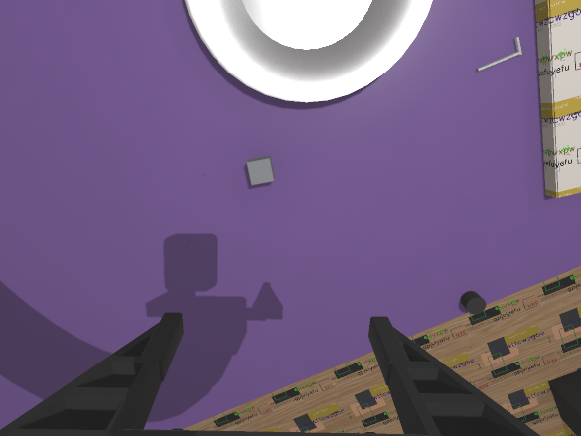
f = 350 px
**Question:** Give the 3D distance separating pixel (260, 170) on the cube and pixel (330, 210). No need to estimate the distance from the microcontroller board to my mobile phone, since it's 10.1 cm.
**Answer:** 7.9 cm.

